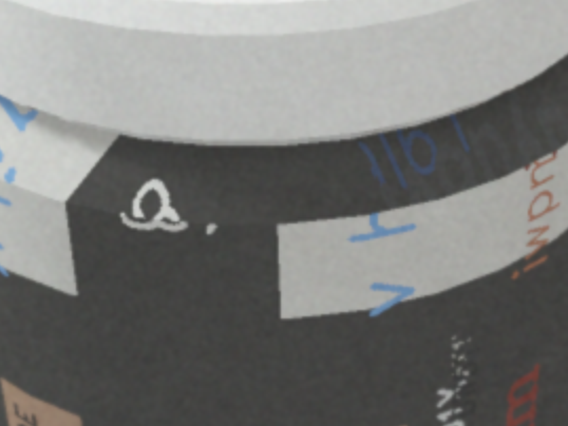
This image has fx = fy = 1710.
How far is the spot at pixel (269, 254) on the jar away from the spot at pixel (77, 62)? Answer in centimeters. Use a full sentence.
The 3D distance between the spot at pixel (269, 254) on the jar and the spot at pixel (77, 62) comes to 2.5 cm.
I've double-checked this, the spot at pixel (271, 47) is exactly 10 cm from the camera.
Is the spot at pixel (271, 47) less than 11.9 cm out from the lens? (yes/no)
Yes
